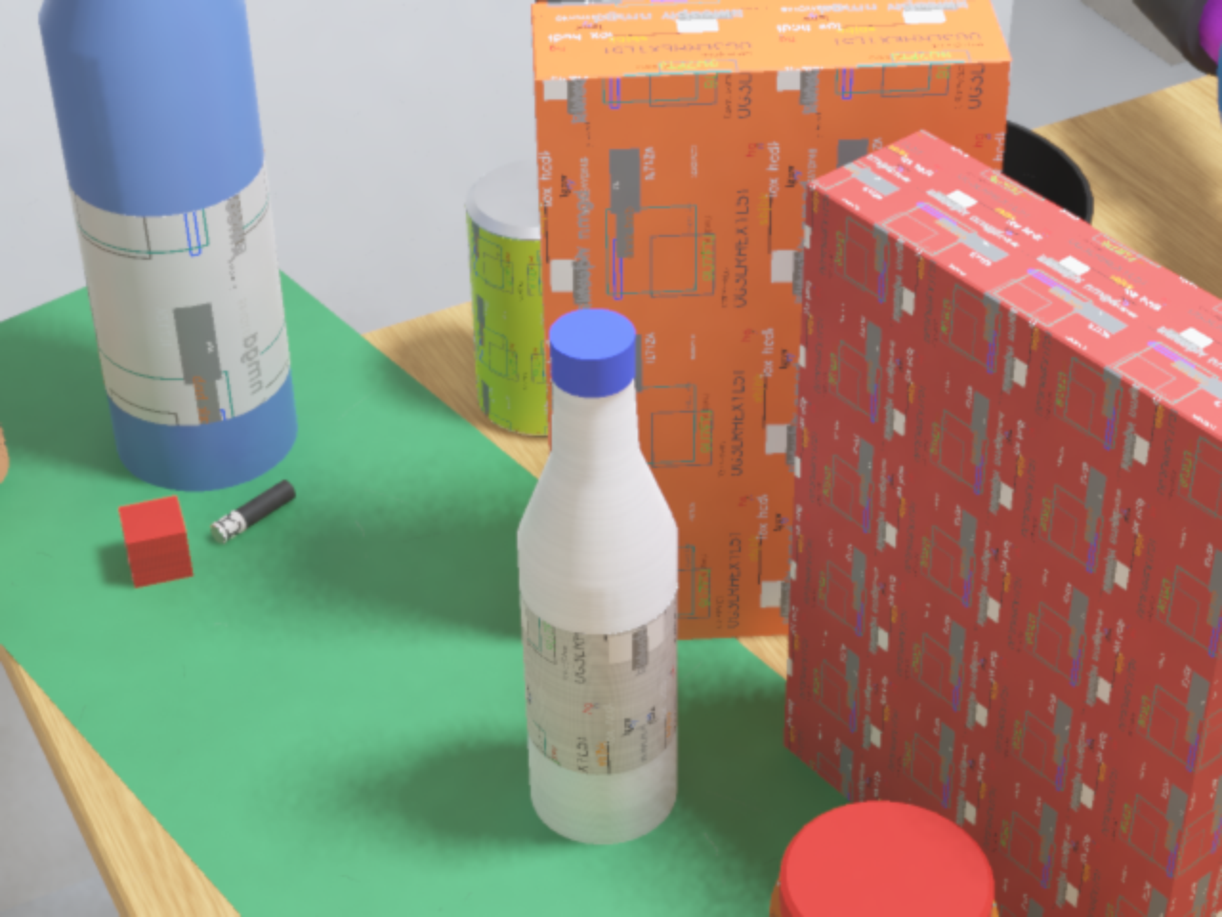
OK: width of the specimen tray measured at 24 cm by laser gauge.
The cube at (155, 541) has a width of 2.6 cm.
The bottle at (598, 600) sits 89.1 cm from the camera.
